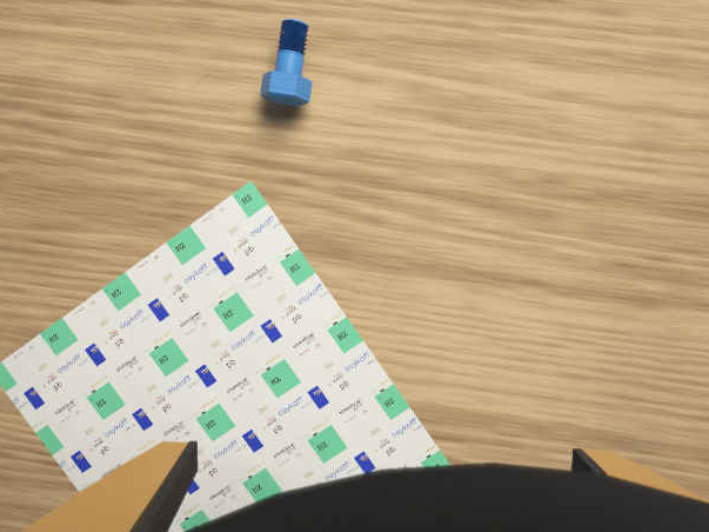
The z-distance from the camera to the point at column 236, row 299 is 325 mm.
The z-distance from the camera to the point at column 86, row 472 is 336 mm.
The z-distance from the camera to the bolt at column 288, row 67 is 292 mm.
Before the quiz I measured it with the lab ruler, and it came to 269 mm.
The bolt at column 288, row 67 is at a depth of 269 mm.
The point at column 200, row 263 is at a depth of 297 mm.
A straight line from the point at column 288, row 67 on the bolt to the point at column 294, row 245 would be 94 mm long.
